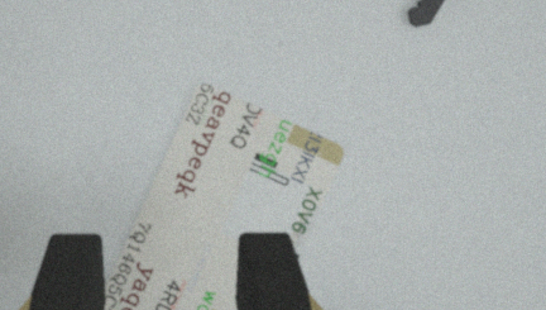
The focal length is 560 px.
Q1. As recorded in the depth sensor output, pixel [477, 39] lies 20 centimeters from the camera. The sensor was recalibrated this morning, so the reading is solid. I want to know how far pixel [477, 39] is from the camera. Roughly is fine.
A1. The camera is 20 centimeters from pixel [477, 39].

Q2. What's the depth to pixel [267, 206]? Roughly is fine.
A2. 19 centimeters.

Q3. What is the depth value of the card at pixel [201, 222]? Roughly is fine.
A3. The depth is 18 centimeters.

